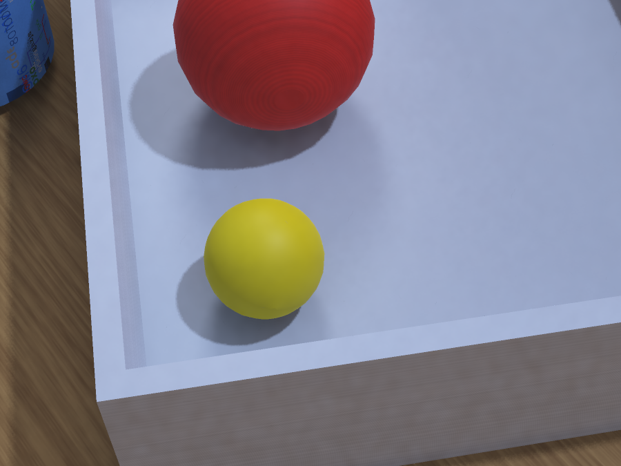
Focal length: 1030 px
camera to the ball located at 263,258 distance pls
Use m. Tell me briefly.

Close to 0.321 m.

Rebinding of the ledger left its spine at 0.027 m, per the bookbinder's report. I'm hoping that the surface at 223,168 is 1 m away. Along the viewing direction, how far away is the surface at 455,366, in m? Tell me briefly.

Close to 0.273 m.

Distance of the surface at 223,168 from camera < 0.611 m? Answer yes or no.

yes

